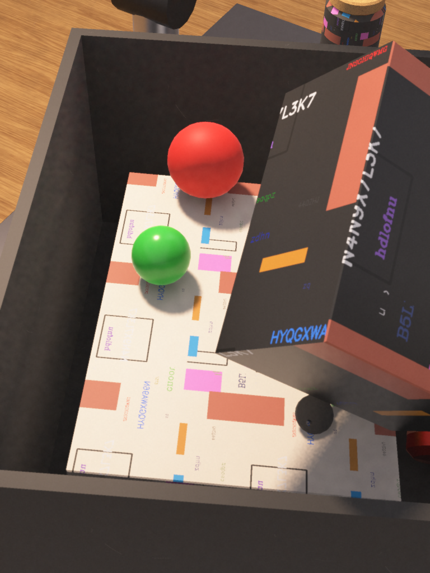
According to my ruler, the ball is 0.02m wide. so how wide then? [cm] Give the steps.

Real size ~ 2.0 cm, as given
There's nothing to calculate: the width is 2.0 cm.
